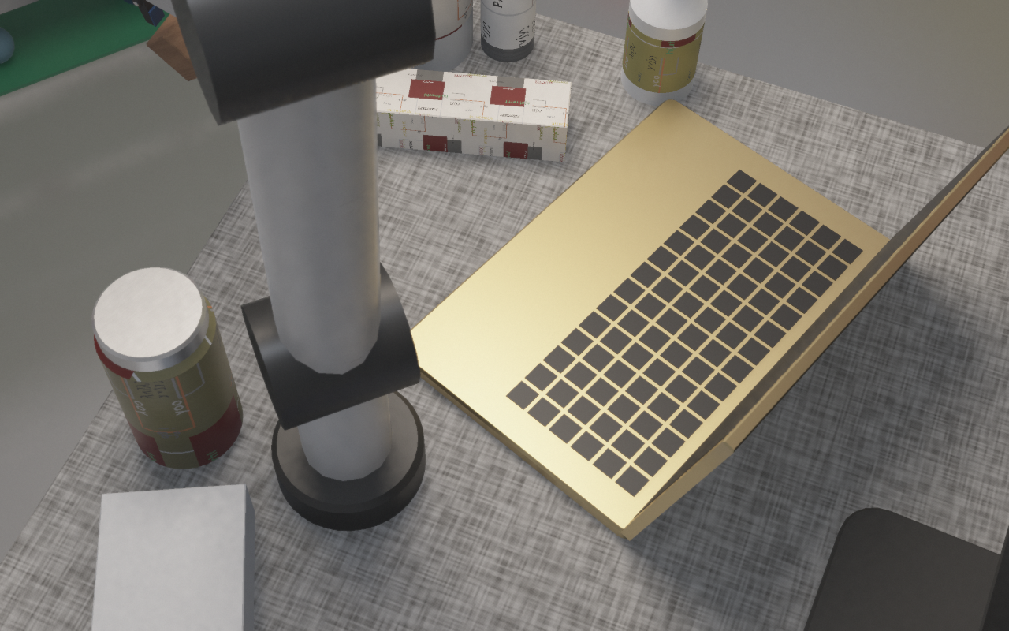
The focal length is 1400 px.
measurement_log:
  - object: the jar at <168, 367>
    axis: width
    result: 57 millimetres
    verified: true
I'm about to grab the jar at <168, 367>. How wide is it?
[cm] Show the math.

Actual size = 5.7 cm (from the question)
Answer: 5.7 cm
